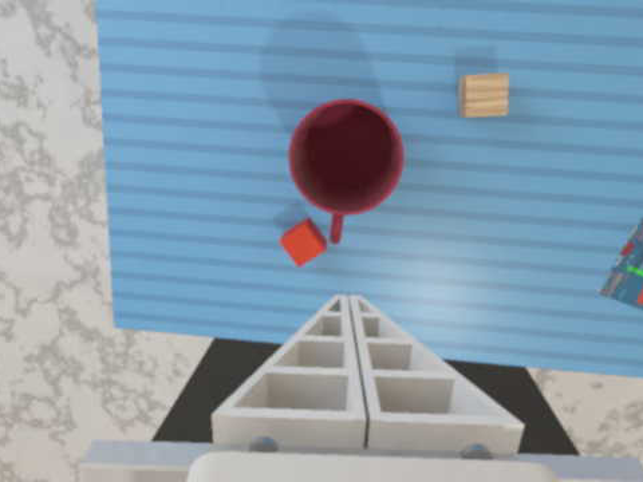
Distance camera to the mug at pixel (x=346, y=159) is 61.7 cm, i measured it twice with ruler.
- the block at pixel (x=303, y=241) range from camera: 61.2 cm
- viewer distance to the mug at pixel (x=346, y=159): 61.7 cm
